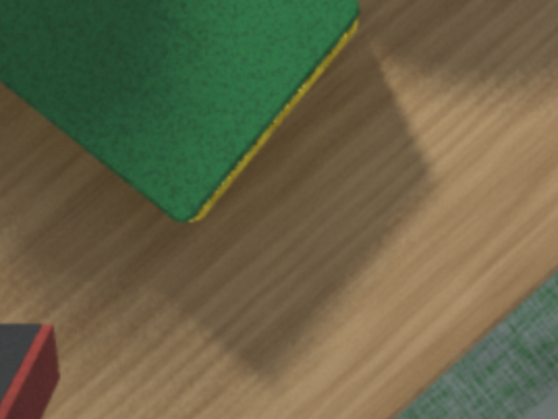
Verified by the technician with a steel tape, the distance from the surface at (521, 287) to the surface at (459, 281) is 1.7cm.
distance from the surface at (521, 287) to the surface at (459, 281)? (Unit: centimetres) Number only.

1.7

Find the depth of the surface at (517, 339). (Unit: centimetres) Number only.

109.5

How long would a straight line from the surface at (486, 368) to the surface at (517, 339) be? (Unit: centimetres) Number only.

4.1

